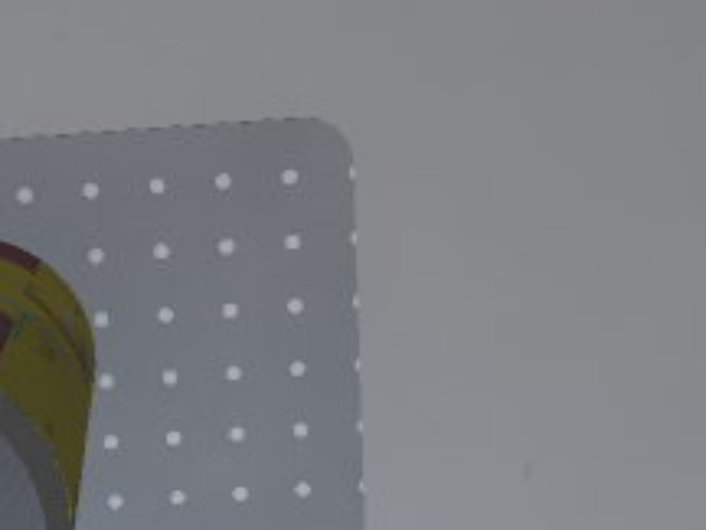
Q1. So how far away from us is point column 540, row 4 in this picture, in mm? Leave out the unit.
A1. 324

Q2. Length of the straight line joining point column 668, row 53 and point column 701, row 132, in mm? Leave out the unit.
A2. 22

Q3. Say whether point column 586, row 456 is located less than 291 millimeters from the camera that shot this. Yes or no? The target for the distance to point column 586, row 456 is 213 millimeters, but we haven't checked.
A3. no

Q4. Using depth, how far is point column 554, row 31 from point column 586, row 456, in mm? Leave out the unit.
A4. 113

